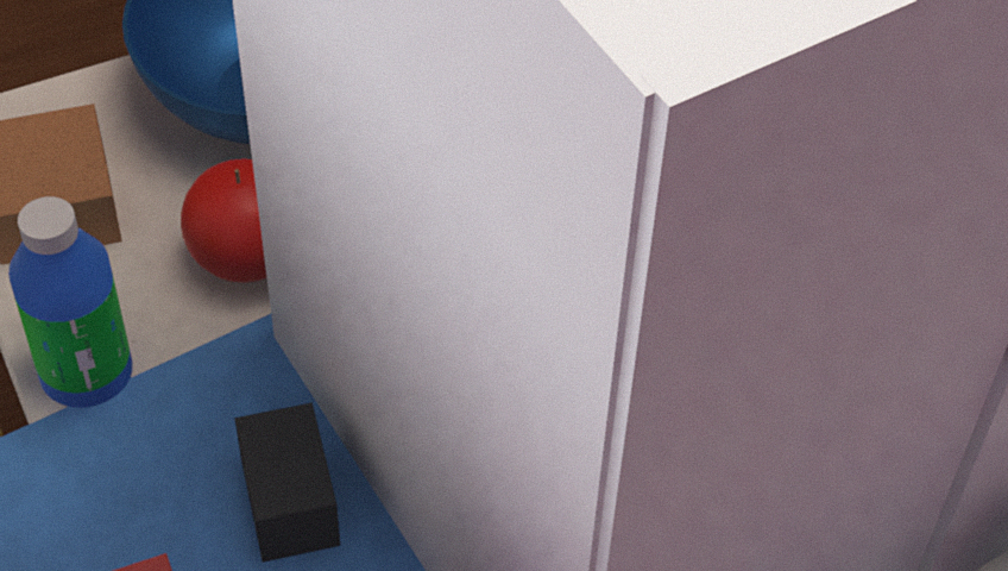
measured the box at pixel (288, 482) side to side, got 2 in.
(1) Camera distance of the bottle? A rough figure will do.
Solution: 45 in
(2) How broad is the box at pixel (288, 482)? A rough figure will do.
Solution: 2 in
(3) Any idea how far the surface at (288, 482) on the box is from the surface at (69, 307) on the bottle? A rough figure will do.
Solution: 7 in
